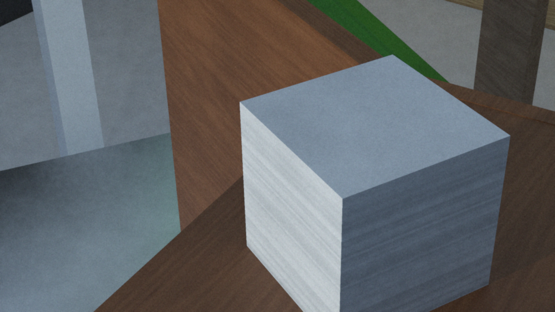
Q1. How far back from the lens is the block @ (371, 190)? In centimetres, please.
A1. 22.6 centimeters

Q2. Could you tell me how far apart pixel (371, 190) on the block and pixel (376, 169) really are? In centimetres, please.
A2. 0.8 centimeters

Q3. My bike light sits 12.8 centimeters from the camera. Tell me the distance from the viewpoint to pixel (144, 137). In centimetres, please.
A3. 266.4 centimeters

